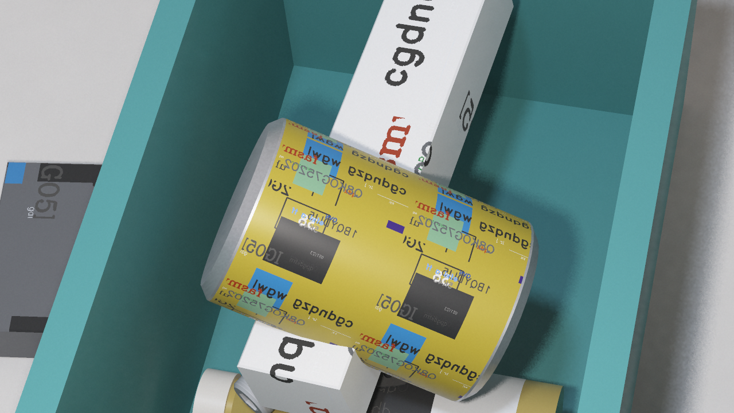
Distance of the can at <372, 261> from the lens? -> 69 cm
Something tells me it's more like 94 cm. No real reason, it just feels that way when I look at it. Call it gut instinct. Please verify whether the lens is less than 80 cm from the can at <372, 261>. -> yes
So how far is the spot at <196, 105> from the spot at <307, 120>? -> 15 cm
